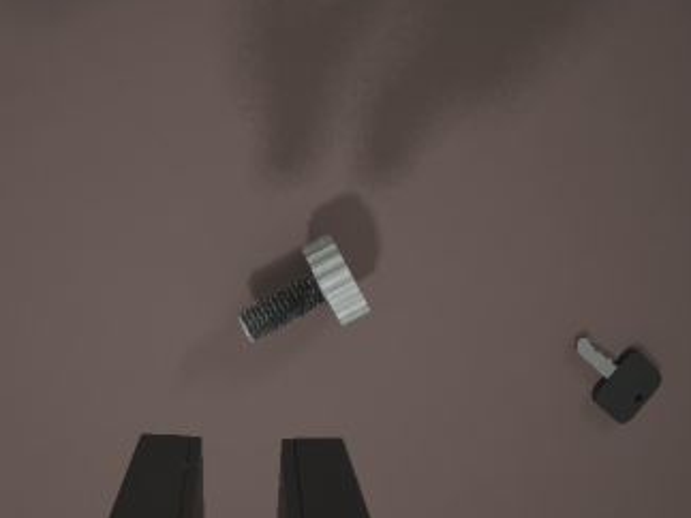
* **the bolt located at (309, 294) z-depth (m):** 0.161
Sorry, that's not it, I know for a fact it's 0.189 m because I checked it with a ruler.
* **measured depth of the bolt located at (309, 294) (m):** 0.189
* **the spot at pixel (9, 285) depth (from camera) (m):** 0.189
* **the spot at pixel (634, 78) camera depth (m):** 0.205
